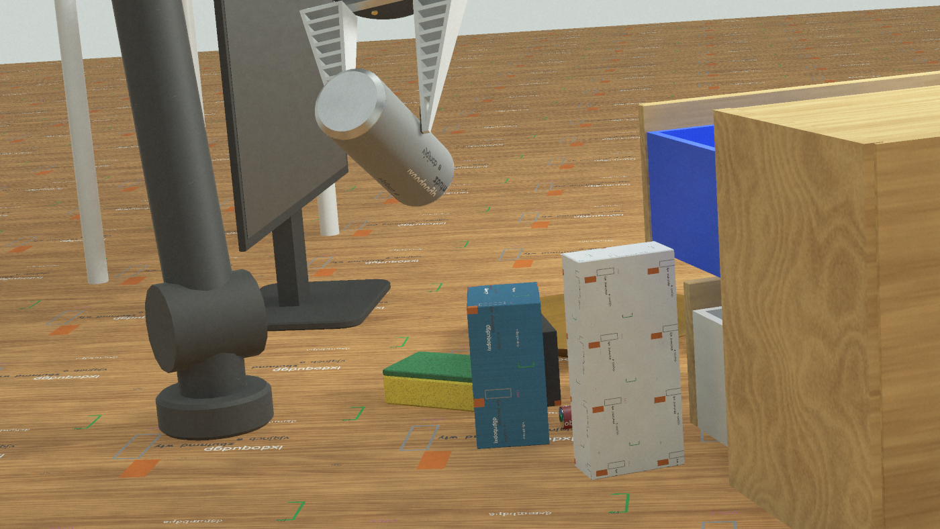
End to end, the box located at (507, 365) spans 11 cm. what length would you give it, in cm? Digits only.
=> 11
